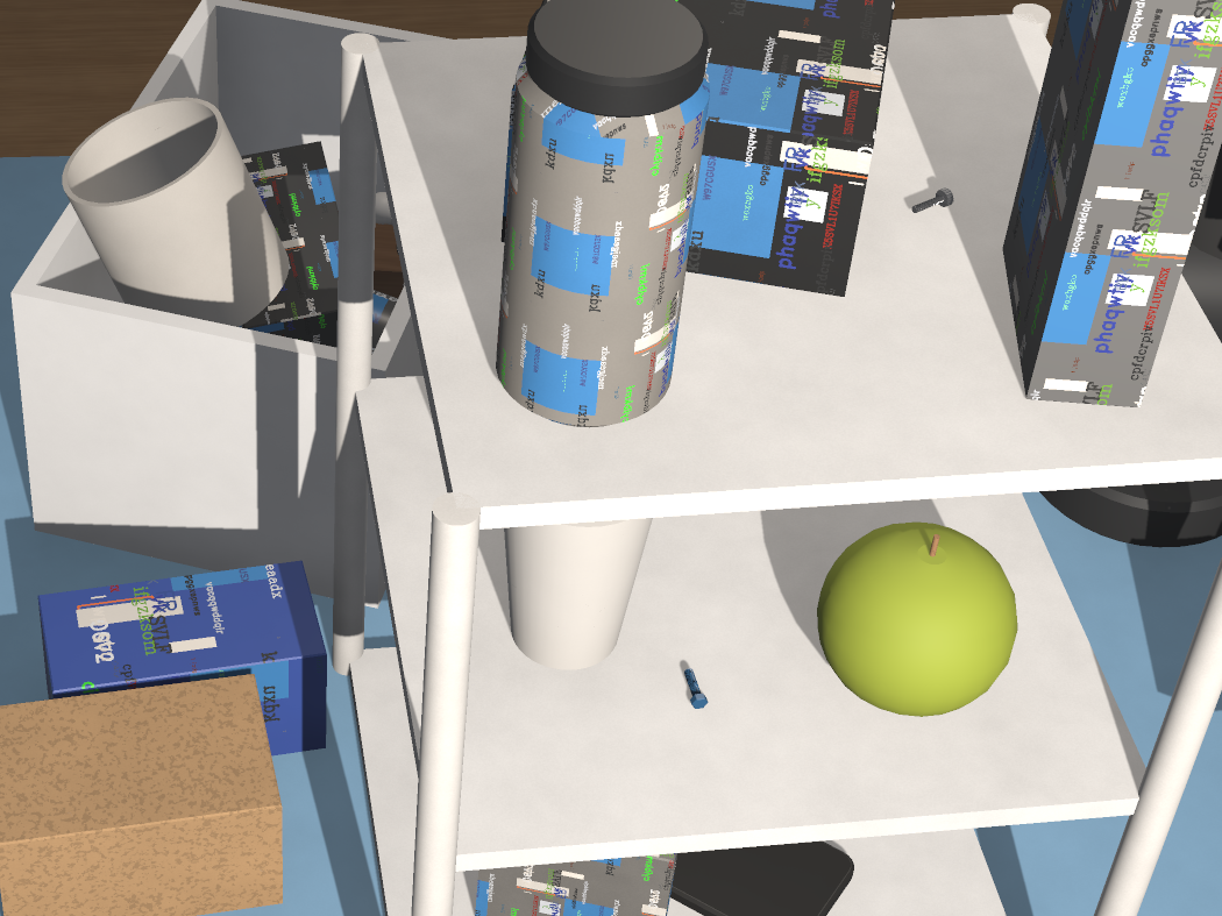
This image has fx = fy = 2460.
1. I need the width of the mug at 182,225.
approx. 8.8 cm
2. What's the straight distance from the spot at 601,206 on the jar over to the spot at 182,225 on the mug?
approx. 50.3 cm
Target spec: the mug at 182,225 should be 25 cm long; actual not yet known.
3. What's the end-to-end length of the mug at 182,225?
approx. 12.9 cm
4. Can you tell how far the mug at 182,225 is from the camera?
approx. 126.7 cm
